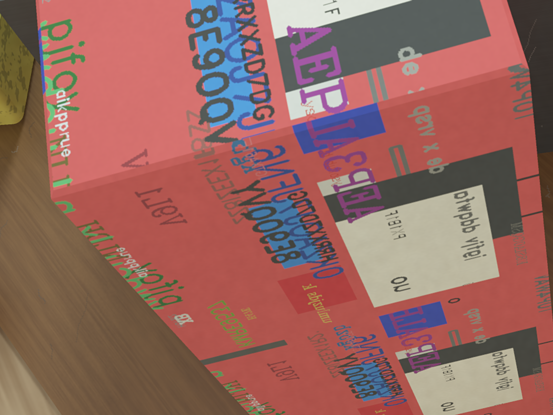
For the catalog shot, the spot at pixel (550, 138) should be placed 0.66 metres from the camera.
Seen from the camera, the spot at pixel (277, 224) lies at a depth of 0.187 metres.
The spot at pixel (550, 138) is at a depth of 0.37 metres.
